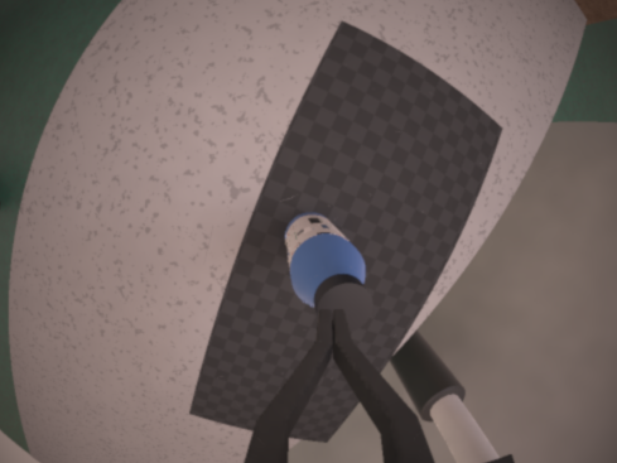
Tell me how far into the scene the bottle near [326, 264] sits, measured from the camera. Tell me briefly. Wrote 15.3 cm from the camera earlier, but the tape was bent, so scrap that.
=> Roughly 15.7 cm from the viewpoint.
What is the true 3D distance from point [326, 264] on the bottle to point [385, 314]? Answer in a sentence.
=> The distance is about 19.7 cm.
